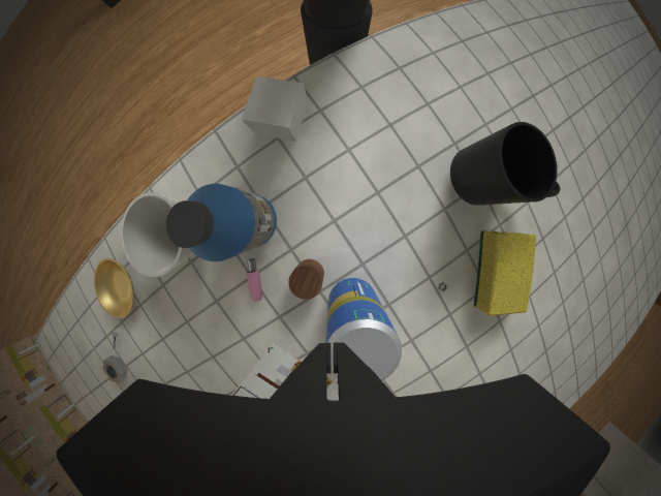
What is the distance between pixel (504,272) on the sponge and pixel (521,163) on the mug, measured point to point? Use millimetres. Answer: About 120 millimetres
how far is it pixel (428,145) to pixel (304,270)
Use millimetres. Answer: About 196 millimetres
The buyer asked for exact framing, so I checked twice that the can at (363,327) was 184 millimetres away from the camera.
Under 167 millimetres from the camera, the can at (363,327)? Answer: Nope
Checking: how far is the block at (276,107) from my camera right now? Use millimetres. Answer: About 256 millimetres
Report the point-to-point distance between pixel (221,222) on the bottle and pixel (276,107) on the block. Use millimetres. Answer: About 144 millimetres
